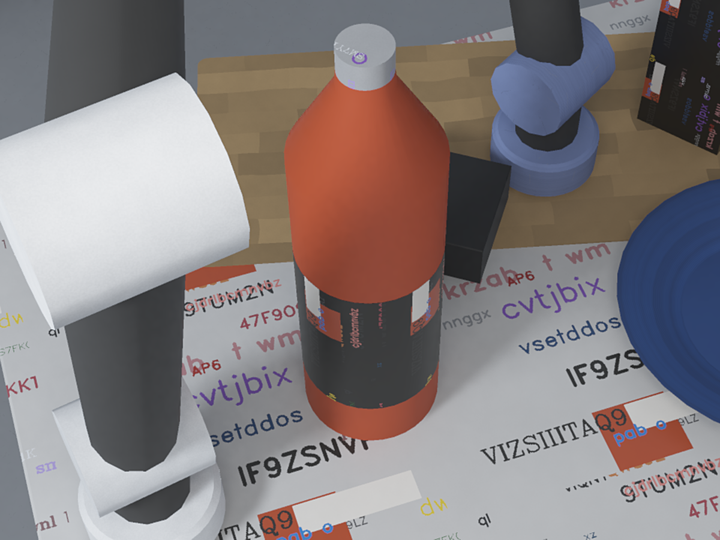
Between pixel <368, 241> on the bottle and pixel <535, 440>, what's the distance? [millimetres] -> roughly 236 millimetres
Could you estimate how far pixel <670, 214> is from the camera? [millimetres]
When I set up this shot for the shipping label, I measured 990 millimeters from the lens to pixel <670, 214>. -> According to the information above, 990 millimetres.
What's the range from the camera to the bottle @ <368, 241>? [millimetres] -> That's 740 millimetres.
